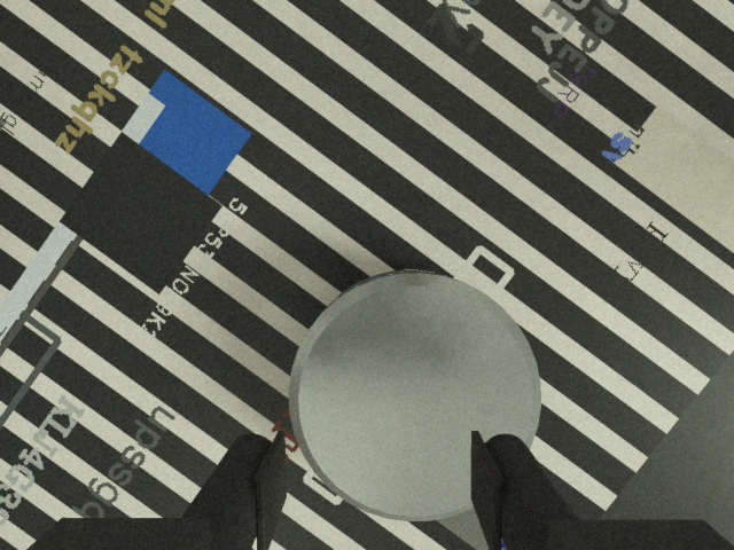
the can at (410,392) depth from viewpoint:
0.158 meters.
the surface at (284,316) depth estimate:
0.193 meters.
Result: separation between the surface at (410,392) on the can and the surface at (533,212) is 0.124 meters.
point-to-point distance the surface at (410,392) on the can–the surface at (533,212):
0.124 meters.
